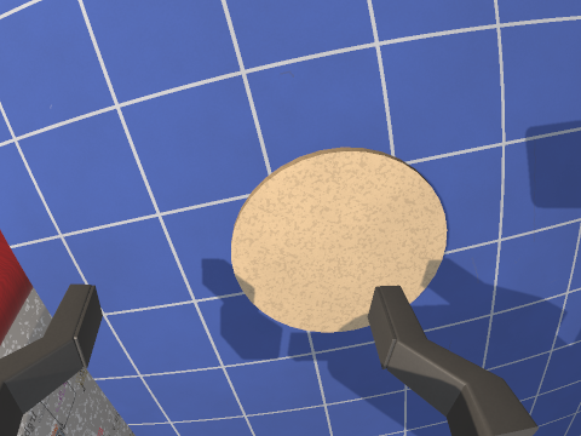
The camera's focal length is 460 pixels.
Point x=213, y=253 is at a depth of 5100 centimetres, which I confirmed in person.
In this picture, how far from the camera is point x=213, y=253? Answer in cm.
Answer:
Roughly 19.9 centimetres. The 5100 centimetres figure must have the wrong number or unit.
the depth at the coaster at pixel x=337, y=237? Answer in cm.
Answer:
It's about 19.3 centimetres away.
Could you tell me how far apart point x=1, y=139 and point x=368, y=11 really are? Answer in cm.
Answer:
Approximately 15.5 centimetres.
